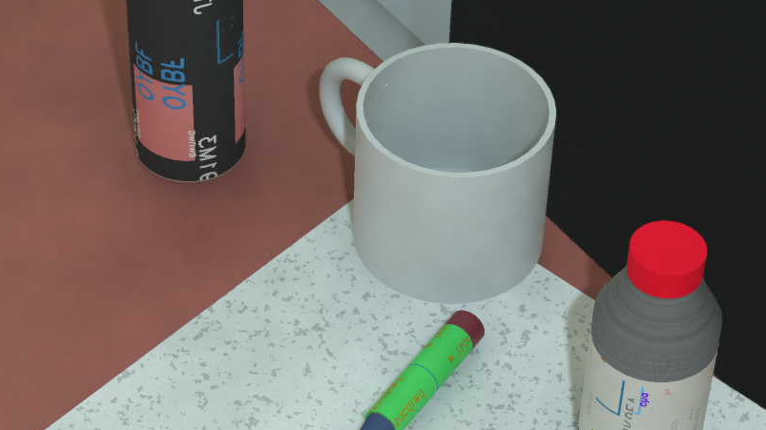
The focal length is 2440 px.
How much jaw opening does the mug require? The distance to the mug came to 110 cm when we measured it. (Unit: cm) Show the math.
Depth ≈ 110.0 cm (as stated)
Edge pixels: (354, 187), (550, 158)
Apparent size = √((550 - 354)² + (187 - 158)²) = 198 px
Physical size = depth × apparent size / focal length = 110.0 × 198 / 2440 = 8.9 cm
